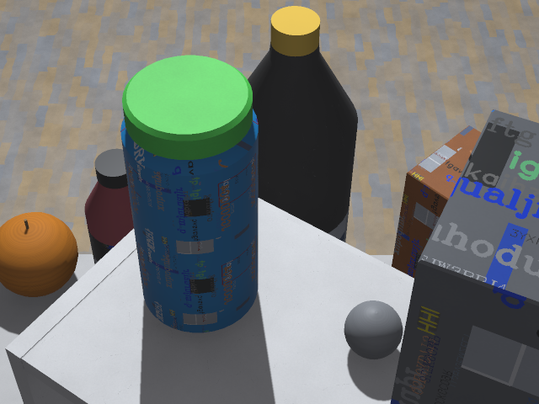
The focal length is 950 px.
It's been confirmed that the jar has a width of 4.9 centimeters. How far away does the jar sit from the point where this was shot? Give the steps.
Real span ≈ 4.9 cm (given)
Edges: (129, 194), (258, 194)
Apparent span = 258 - 129 = 129 px
Depth = focal length * real span / apparent span = 950 * 4.9 / 129 = 36.1 cm
